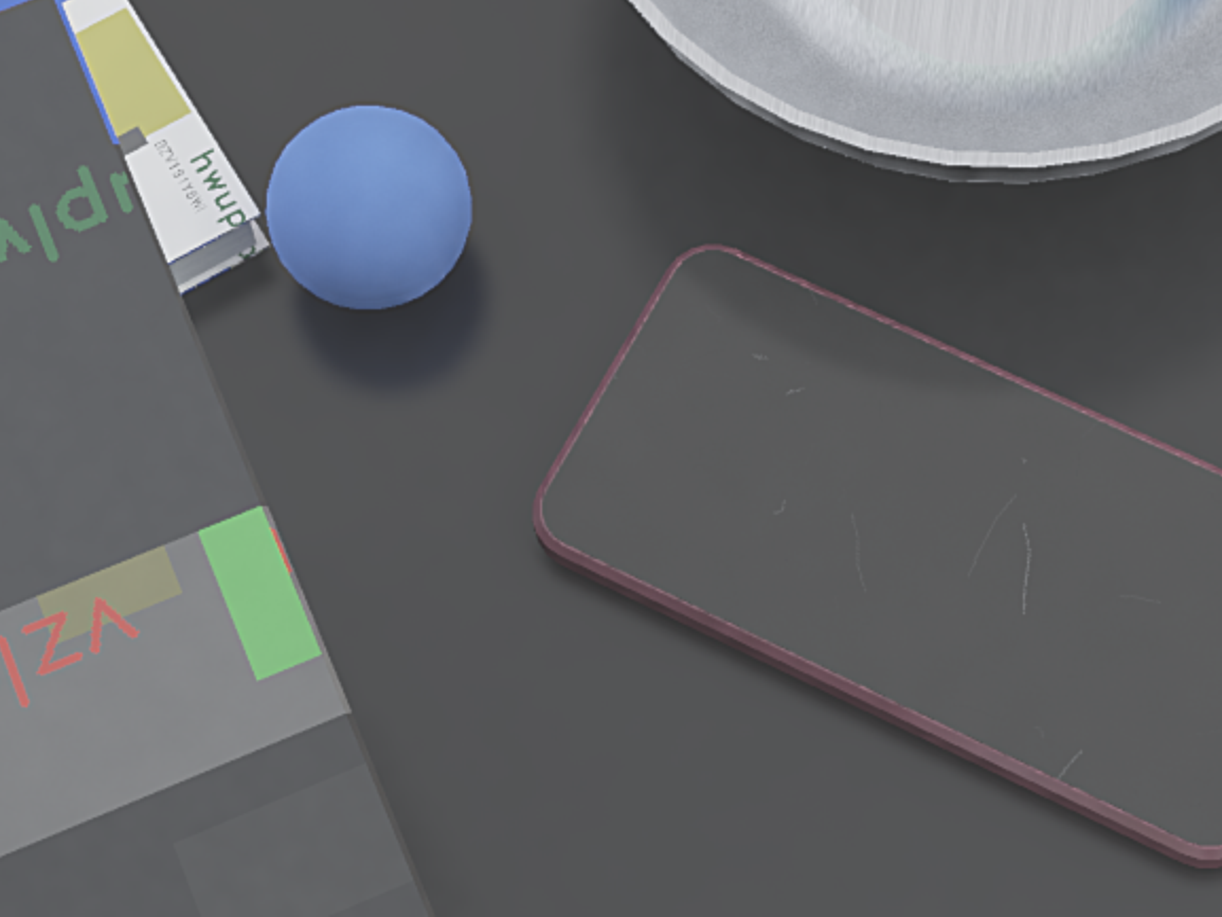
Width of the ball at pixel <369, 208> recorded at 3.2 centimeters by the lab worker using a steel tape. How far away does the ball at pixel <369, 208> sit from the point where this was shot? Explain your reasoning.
Physical size ≈ 3.2 cm (given)
Edges: (267, 207), (471, 207)
Size in pixels = 471 - 267 = 204 px
Focal length ≈ 3930 px
Distance = focal length × physical size / size in pixels = 3930 × 3.2 / 204 = 61.6 cm
